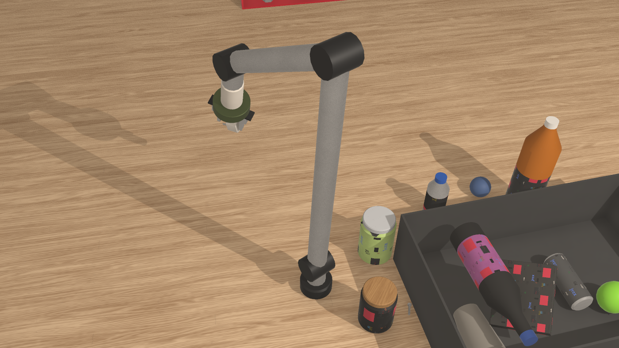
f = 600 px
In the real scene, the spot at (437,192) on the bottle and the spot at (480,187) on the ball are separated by 0.16 m, point to point.
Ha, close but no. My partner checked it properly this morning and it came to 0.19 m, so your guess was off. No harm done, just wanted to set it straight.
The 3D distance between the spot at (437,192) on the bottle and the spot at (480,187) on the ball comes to 0.19 m.
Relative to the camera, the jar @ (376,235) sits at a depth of 1.66 m.
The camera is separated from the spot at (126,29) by 2.65 m.
